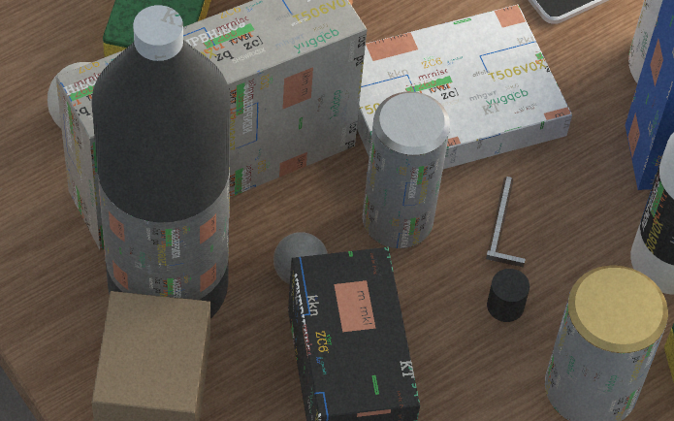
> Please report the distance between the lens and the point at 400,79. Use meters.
Somewhere near 1.57 m.
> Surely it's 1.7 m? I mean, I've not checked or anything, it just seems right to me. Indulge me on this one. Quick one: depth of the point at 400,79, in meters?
Approximately 1.57 m.
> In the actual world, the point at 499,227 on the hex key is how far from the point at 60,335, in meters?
About 0.33 m apart.
